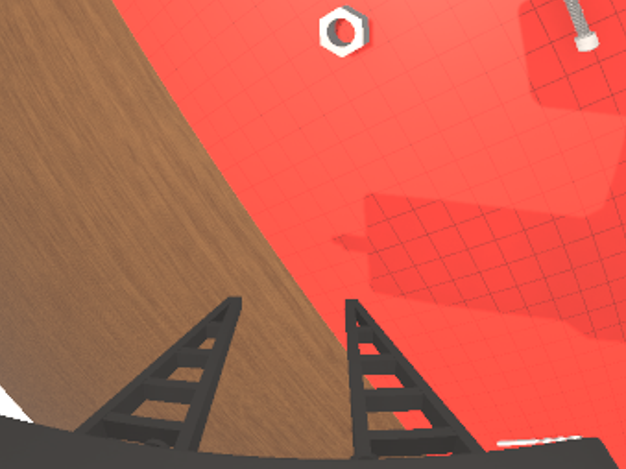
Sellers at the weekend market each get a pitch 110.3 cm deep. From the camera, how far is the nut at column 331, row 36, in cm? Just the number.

16

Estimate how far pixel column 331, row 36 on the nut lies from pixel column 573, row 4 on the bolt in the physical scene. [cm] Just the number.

8.6

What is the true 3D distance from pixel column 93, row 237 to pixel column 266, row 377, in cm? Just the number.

73.3

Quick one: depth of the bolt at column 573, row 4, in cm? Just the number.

12.1

